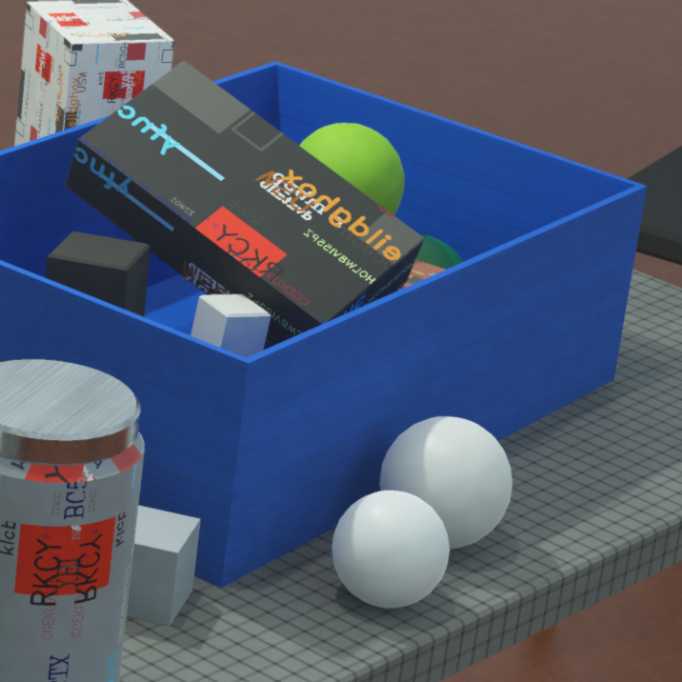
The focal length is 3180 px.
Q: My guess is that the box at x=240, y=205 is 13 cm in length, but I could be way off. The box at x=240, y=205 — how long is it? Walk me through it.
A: Distance from the camera ≈ 166.9 cm
Edges: (110, 115), (366, 304)
Span in pixels = √((366 − 110)² + (304 − 115)²) = 318 px
Real span = distance from the camera × span in pixels ÷ focal length = 166.9 × 318 ÷ 3180 = 16.7 cm
